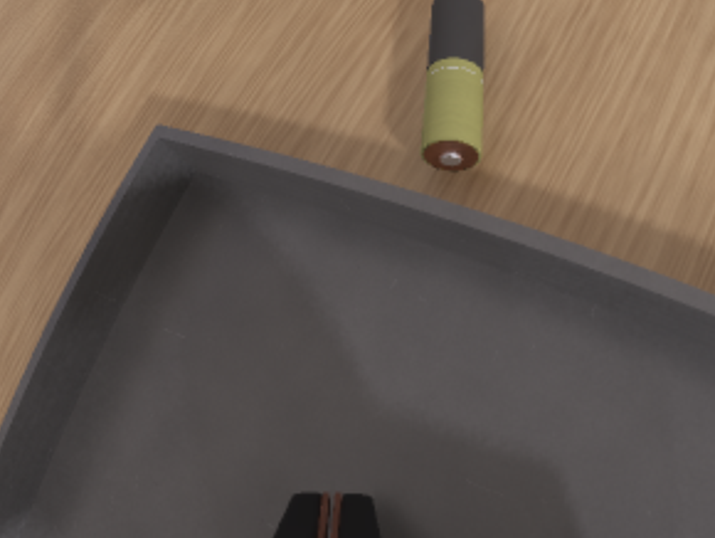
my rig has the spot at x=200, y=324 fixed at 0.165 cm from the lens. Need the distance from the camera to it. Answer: Roughly 0.165 meters. The 0.165 cm figure must have the wrong number or unit.
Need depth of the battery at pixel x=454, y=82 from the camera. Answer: About 0.152 meters
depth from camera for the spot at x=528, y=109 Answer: About 0.158 meters
